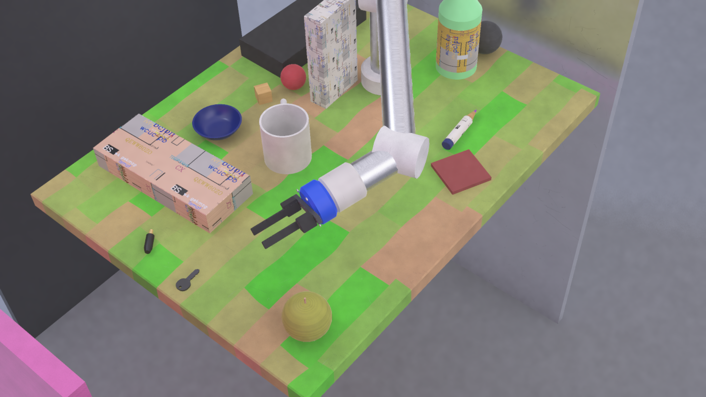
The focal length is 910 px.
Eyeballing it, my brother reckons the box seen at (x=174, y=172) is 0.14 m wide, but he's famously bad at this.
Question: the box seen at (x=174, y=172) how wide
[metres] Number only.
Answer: 0.1

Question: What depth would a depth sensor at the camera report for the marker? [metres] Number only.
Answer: 1.43

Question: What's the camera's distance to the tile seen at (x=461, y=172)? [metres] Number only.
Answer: 1.38

